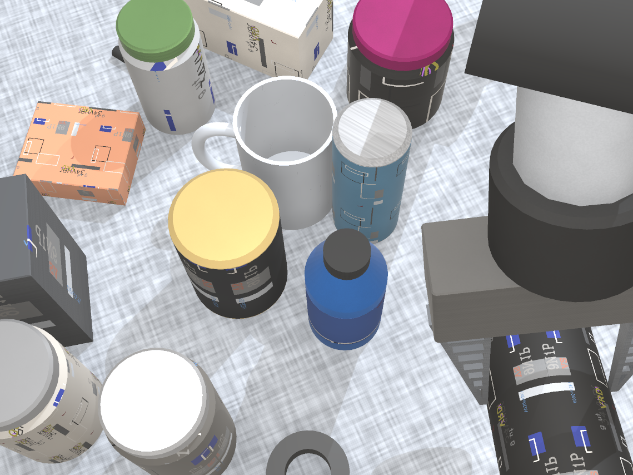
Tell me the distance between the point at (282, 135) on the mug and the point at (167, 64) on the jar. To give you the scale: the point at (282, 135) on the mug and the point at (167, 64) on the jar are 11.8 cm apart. 11.8 cm, as you mentioned.
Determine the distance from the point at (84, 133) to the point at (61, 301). 18.5 cm
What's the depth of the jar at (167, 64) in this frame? The depth is 64.1 cm.
